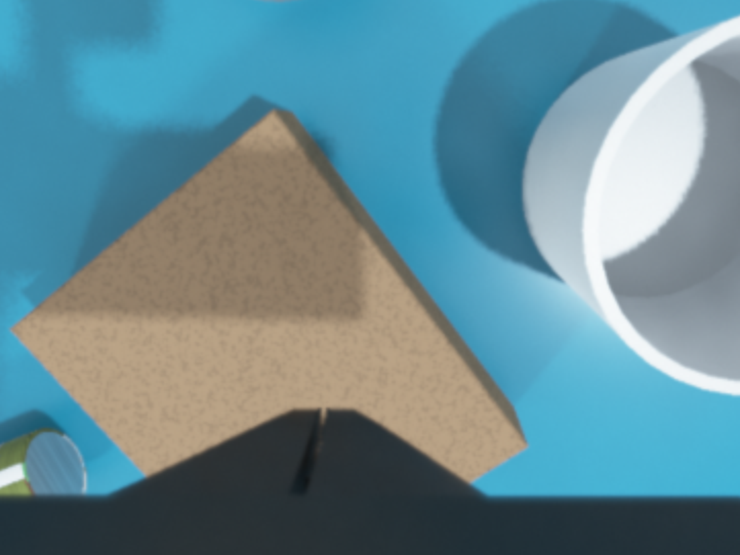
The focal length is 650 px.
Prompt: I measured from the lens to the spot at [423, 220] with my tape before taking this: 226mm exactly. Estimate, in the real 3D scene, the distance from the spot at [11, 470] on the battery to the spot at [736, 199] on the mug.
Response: It comes to 262mm.

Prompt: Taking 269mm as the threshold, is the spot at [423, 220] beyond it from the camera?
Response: no

